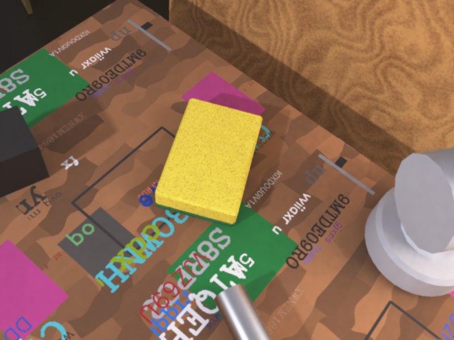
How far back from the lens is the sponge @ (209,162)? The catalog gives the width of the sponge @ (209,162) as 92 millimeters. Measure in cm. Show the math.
Physical size = 9.2 cm (your figure)
Edge pixels: (170, 151), (248, 172)
Size in pixels = √((248 − 170)² + (172 − 151)²) = 81 px
Focal length ≈ 510 px
Depth = focal length × physical size ÷ size in pixels = 510 × 9.2 ÷ 81 = 57.9 cm
